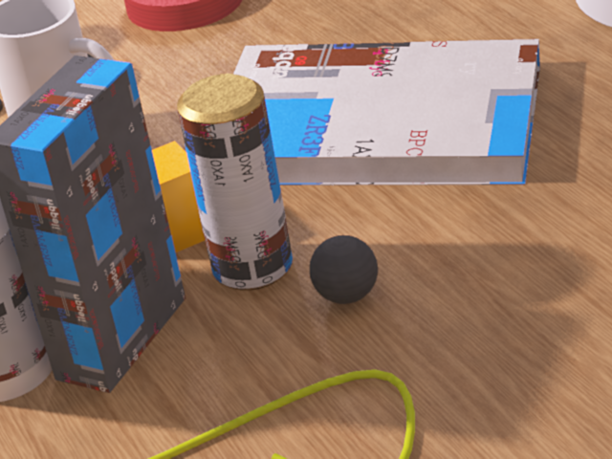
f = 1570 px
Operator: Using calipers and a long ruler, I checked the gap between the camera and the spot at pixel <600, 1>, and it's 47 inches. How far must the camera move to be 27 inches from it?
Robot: 20 inches
